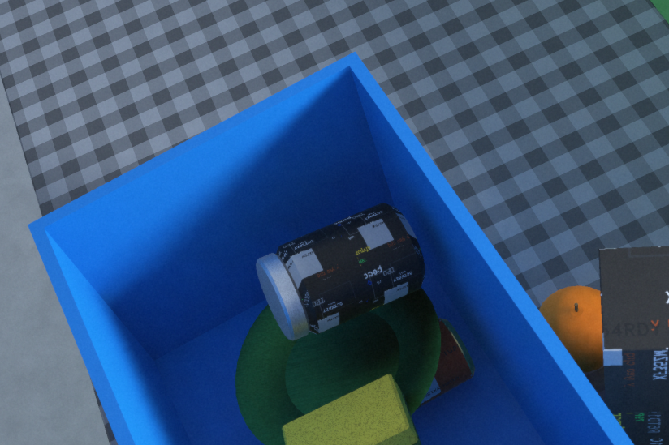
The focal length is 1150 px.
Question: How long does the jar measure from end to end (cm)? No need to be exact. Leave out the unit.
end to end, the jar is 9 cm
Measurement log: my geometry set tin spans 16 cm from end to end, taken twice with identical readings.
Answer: 9

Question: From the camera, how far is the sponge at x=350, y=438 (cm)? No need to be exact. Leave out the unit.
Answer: 60

